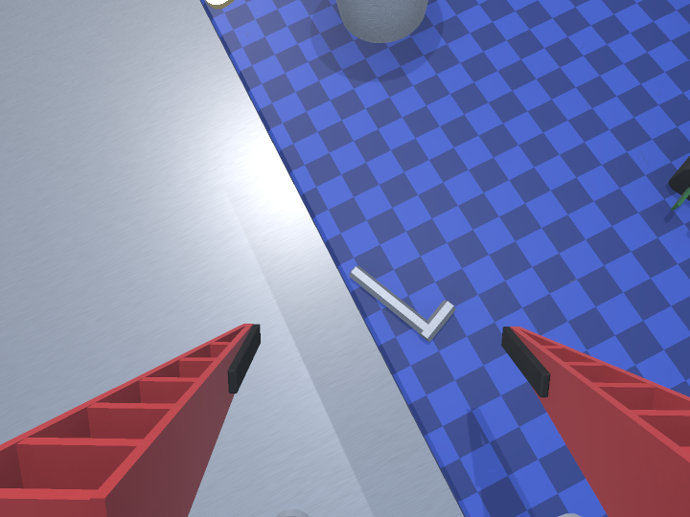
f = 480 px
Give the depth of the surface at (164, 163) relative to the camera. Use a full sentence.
Seen from the camera, the surface at (164, 163) lies at a depth of 112.4 centimeters.
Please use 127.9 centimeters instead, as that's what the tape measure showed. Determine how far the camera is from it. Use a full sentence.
The camera sees the surface at (164, 163) at a depth of 127.9 centimeters.
